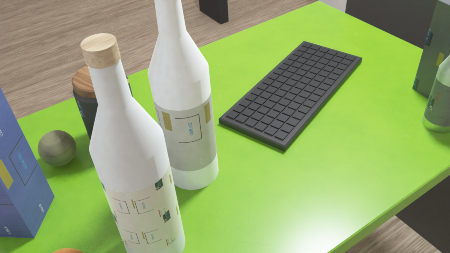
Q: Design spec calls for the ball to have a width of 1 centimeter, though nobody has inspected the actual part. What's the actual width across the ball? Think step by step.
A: Depth ≈ 65.3 cm
Opposite edges: (43, 161), (70, 134)
Size in the image = sqrt((70 - 43)^2 + (161 - 134)^2) = 38 px
Focal length ≈ 430 px
Actual size = depth * size in the image / focal length = 65.3 * 38 / 430 = 5.8 cm
